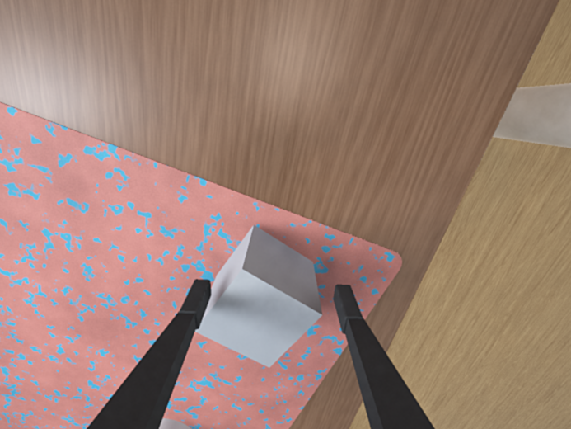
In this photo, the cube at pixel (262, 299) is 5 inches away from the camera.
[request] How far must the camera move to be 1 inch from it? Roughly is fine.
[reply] 4 inches
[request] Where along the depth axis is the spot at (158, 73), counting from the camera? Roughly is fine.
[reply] roughly 5 inches
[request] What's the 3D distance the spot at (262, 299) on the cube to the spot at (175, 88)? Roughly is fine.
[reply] roughly 5 inches
